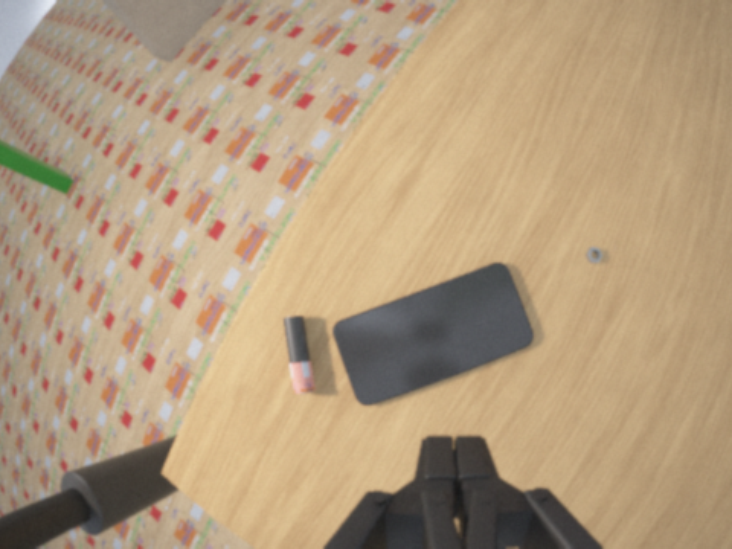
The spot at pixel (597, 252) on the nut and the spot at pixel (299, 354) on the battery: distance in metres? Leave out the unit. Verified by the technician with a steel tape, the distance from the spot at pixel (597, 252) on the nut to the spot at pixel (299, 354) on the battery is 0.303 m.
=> 0.303
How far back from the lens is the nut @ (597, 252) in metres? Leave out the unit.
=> 0.323
